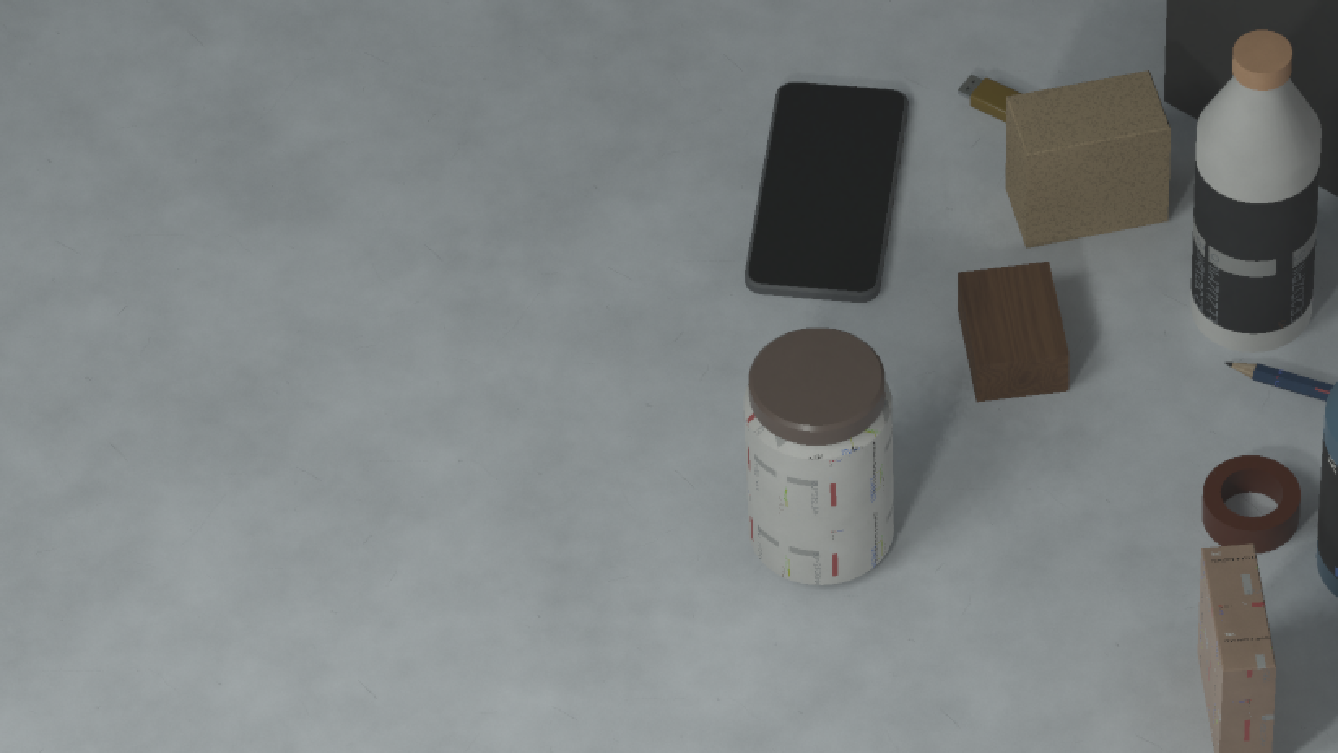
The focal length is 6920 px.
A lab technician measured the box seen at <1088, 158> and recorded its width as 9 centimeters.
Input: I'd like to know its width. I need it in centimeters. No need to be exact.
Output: 9
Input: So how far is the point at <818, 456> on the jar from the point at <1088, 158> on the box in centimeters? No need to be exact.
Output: 29
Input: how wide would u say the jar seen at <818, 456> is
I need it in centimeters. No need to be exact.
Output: 7
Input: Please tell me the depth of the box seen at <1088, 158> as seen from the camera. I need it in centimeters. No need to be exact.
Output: 374
